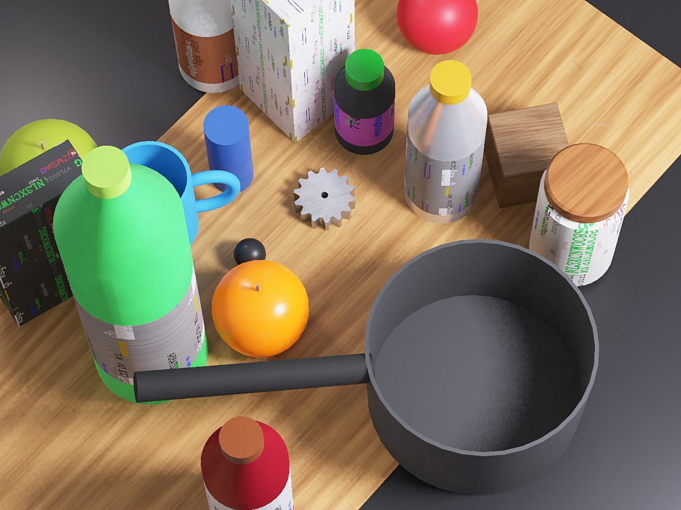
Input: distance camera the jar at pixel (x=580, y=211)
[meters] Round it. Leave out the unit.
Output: 1.5
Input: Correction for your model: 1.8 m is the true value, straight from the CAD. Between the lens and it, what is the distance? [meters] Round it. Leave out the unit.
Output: 1.8
